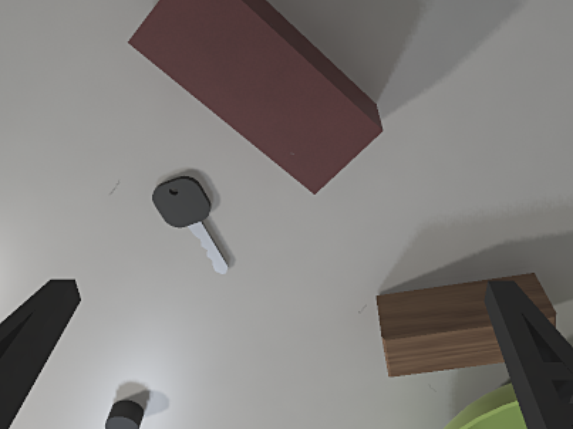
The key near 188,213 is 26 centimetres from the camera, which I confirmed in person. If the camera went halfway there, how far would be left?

13 centimetres

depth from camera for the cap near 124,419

approximately 32.4 centimetres

